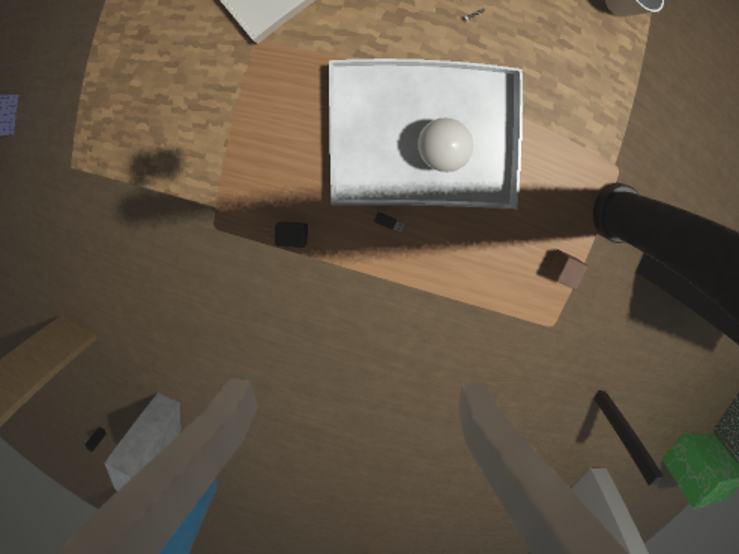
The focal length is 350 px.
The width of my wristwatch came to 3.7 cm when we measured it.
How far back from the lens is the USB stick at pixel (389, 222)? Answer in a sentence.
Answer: The depth is 45.6 cm.
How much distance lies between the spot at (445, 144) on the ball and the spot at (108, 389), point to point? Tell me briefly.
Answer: approx 249.8 cm
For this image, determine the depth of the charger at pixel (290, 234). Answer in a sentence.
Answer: I'd estimate 45.2 cm.
